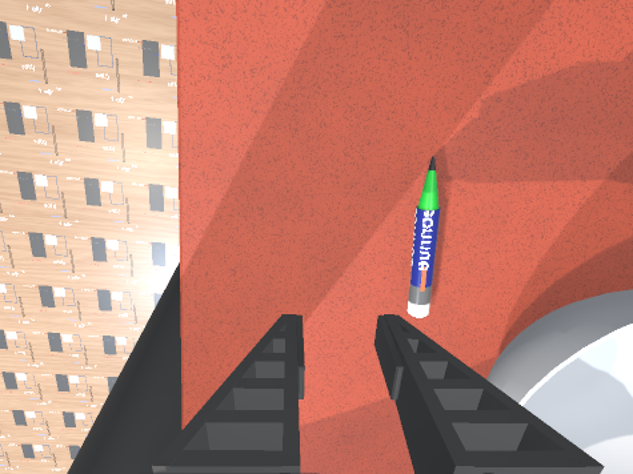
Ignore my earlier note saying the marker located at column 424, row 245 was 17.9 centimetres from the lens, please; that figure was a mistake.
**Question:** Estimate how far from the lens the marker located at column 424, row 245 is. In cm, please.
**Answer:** 22.4 cm

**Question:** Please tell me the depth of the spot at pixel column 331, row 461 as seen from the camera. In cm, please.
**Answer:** 29.6 cm

